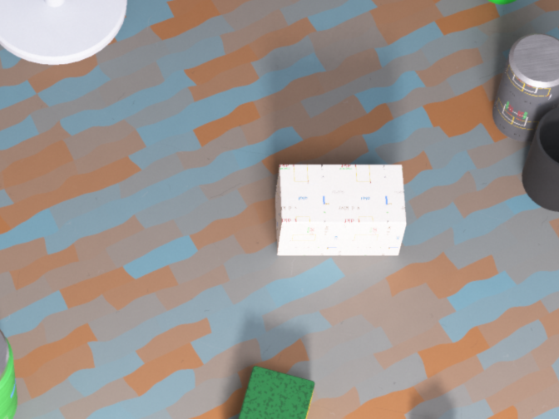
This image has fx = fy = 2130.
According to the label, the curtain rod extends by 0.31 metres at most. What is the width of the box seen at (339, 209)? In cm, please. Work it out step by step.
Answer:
Distance from the camera ≈ 215.8 cm
Opposite edges: (275, 209), (404, 209)
Size in the image = 404 − 275 = 129 px
Real size = distance from the camera × size in the image ÷ focal length = 215.8 × 129 ÷ 2130 = 13.1 cm
